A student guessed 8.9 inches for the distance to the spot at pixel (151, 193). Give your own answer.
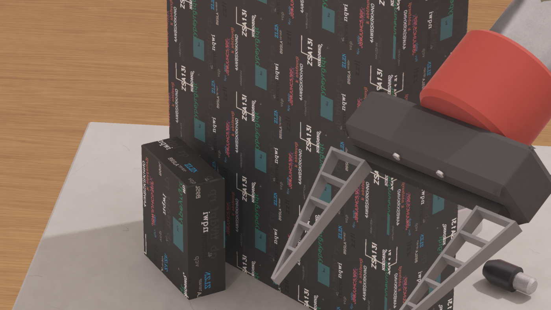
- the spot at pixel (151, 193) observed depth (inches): 55
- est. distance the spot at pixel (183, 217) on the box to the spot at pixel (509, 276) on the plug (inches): 8.3
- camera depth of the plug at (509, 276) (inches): 54.5
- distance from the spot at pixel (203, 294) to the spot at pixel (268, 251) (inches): 2
